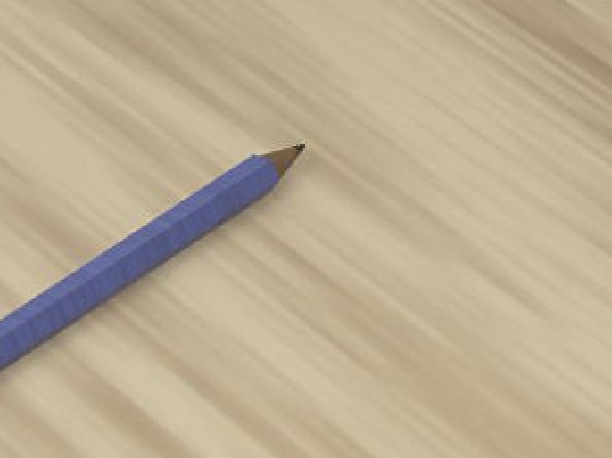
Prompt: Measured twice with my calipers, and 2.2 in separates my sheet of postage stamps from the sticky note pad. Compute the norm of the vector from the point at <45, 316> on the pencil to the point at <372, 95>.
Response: about 4.2 in

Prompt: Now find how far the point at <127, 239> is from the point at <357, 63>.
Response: about 3.5 in

